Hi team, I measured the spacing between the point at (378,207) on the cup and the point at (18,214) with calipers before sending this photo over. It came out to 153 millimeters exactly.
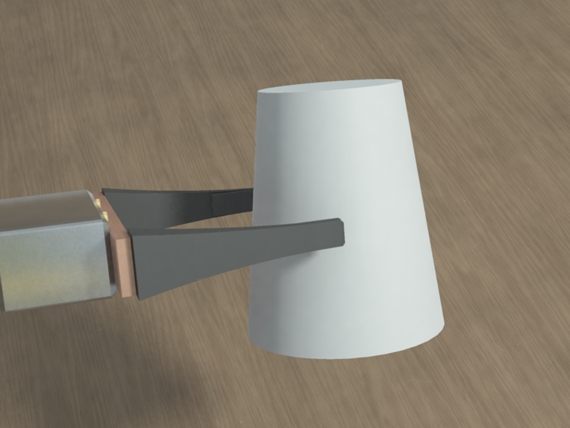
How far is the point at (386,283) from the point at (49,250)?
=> 143 millimeters
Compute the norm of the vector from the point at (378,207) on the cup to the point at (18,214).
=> 153 millimeters
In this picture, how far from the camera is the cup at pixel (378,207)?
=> 409 millimeters
